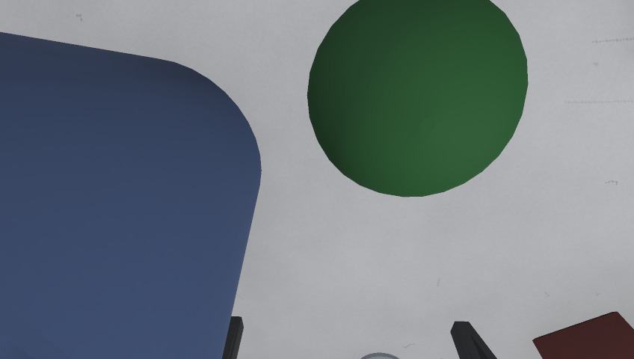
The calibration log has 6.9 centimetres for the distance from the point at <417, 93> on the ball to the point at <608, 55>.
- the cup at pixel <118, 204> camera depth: 3.3 centimetres
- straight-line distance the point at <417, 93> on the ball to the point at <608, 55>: 6.9 centimetres
